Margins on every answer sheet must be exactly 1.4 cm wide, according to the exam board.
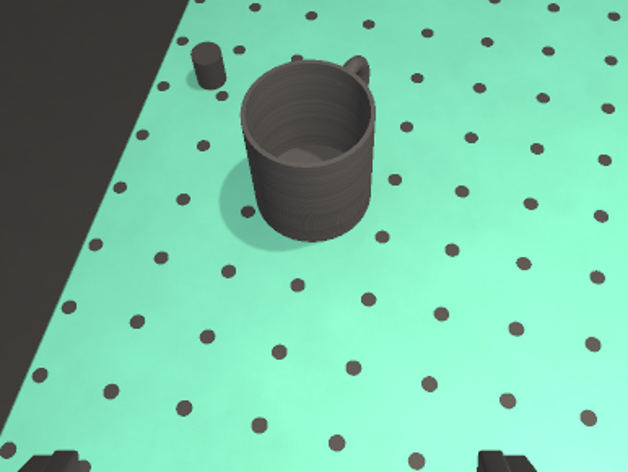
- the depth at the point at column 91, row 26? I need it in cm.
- ~178.6 centimetres
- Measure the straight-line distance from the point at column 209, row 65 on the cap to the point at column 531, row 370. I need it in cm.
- ~31.8 centimetres
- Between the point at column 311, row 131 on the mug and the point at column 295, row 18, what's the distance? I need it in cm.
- ~13.5 centimetres
